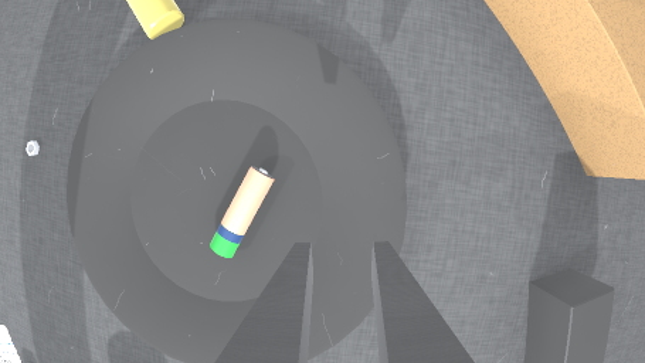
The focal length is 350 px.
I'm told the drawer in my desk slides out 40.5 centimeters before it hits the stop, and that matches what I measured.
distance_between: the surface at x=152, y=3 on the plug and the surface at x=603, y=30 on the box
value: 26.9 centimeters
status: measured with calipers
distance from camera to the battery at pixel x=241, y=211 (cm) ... 20
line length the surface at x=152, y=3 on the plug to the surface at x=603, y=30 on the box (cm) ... 26.9
